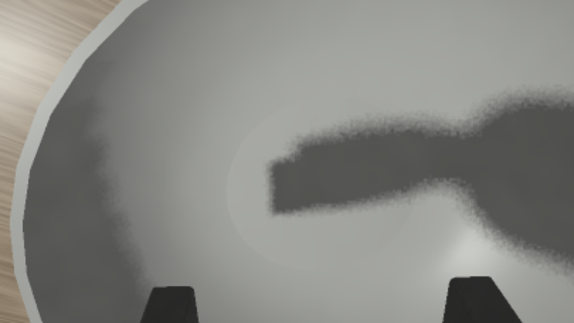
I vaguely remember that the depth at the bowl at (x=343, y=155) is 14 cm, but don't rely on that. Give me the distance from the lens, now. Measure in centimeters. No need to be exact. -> 16 cm
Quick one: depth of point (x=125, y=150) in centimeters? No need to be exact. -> 13 cm
